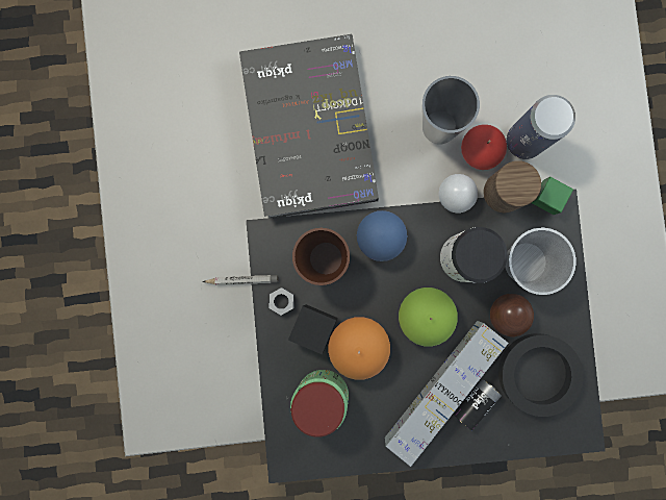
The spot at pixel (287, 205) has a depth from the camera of 32.4 inches.
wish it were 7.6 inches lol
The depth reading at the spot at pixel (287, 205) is 32.4 inches.
